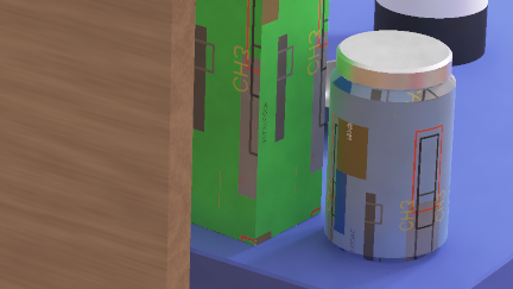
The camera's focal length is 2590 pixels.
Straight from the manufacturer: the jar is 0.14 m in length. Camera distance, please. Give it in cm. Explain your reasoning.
Physical size = 14.0 cm (given)
Endpoints: (384, 262), (395, 31)
Apparent size = √((395 − 384)² + (262 − 31)²) = 231 px
Depth = focal length × physical size ÷ apparent size = 2590 × 14.0 ÷ 231 = 157.0 cm
